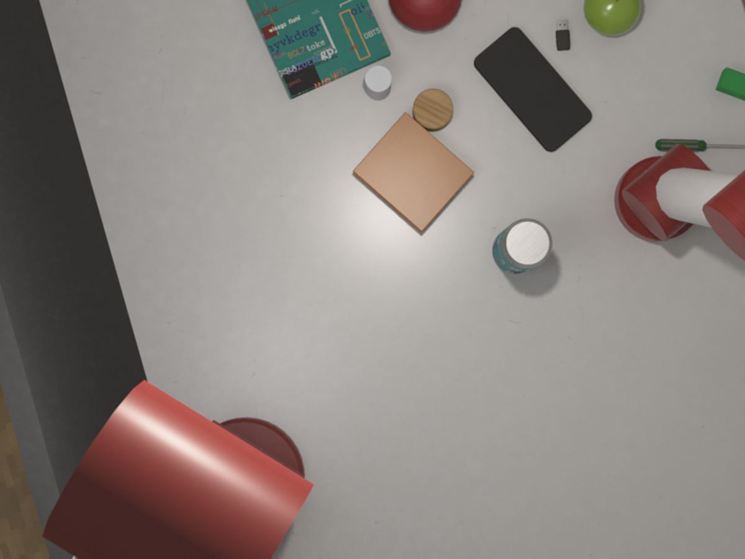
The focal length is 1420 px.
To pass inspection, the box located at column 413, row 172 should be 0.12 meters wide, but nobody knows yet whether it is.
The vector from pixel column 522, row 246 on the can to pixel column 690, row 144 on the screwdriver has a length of 0.27 meters.
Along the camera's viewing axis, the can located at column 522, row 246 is 1.49 meters out.
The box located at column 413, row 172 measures 0.1 meters across.
